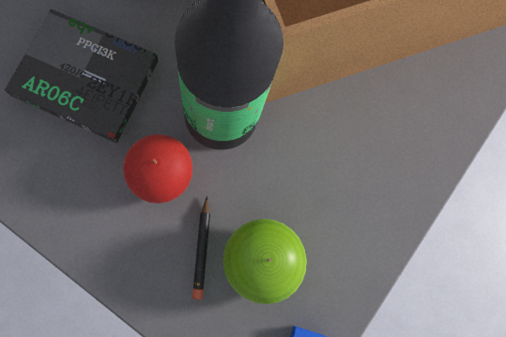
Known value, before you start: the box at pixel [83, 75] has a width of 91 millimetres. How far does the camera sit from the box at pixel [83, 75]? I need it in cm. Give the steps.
Actual size ~ 9.1 cm (given)
Endpoints: (28, 50), (138, 99)
Size in the image = sqrt((138 - 28)**2 + (99 - 50)**2) = 120 px
Focal length ~ 560 px
Distance from the camera = focal length * actual size / size in the image = 560 * 9.1 / 120 = 42.5 cm
